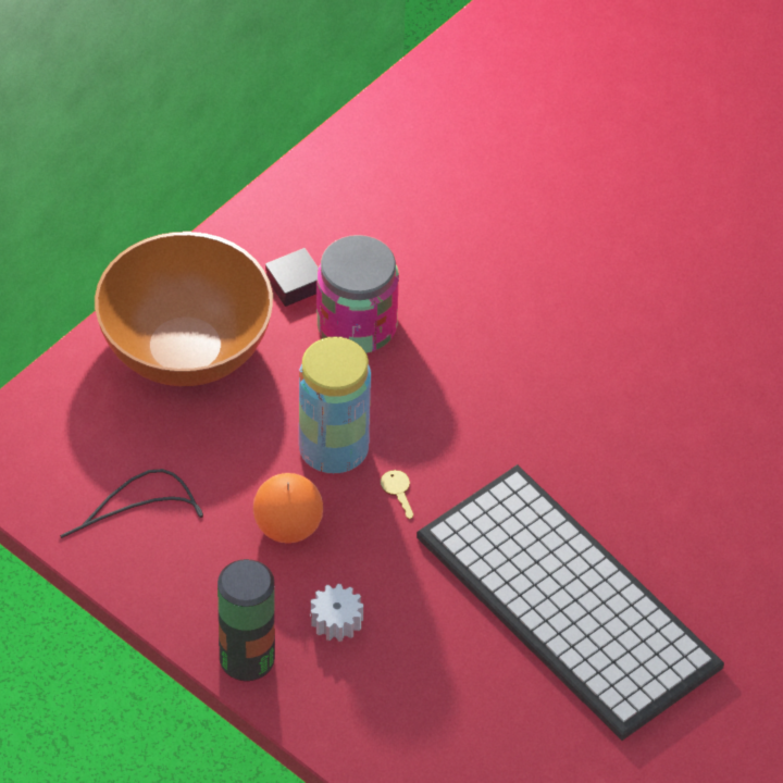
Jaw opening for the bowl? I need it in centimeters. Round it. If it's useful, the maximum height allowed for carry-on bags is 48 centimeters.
18 centimeters
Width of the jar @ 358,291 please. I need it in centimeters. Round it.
8 centimeters
